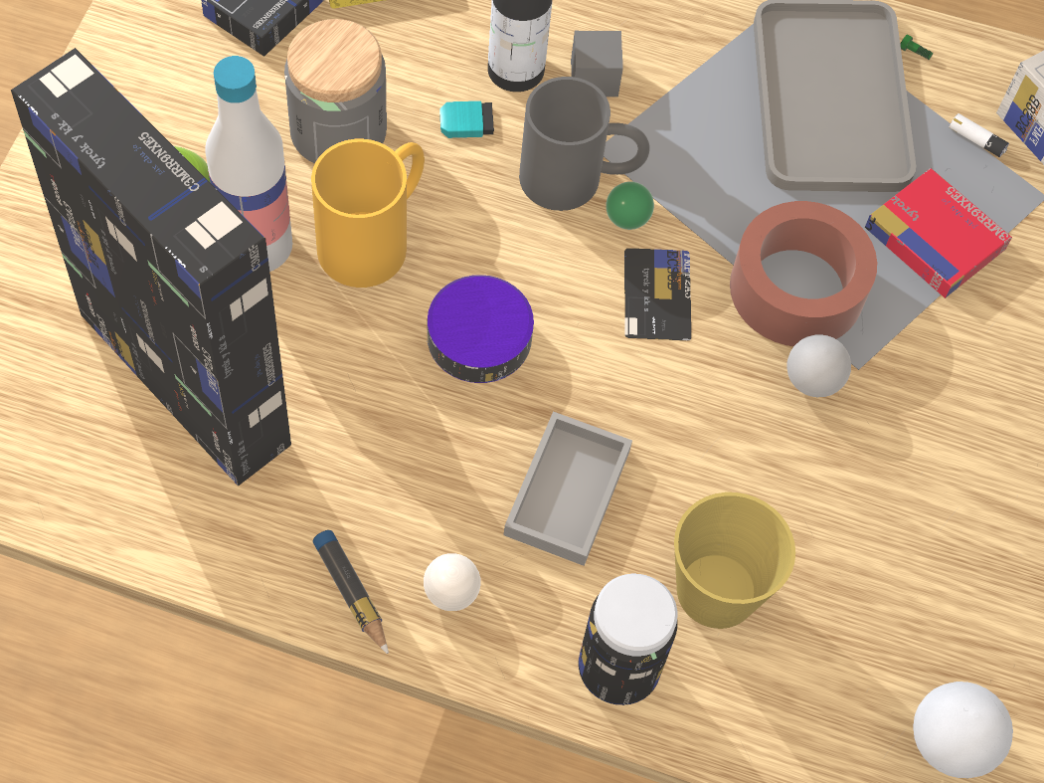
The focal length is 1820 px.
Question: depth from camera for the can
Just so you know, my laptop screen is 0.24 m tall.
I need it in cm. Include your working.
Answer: True size ≈ 8.4 cm
Edges: (427, 328), (532, 328)
Size in the image = 532 - 427 = 105 px
Distance from the camera = focal length × true size / size in the image = 1820 × 8.4 / 105 = 145.6 cm
